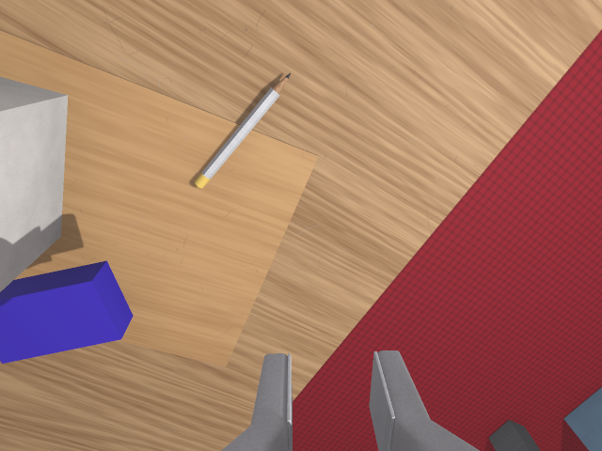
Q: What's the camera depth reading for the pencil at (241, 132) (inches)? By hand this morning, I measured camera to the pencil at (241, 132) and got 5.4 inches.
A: Using the given value, 5.4 inches.
